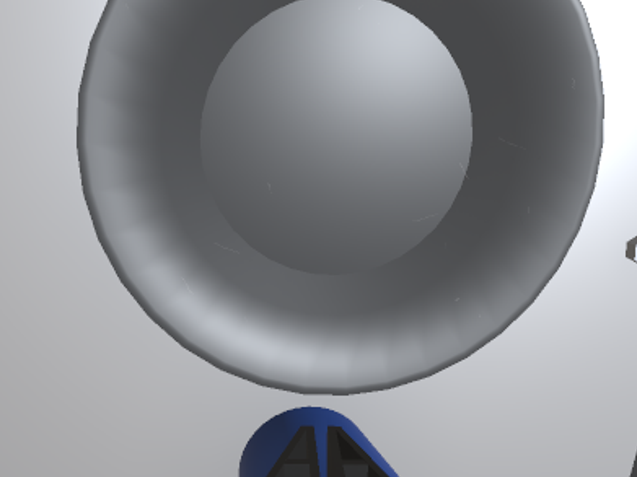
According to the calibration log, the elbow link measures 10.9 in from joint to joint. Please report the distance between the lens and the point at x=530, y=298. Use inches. 8.5 in
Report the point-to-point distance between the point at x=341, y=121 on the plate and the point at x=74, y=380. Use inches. 4.9 in
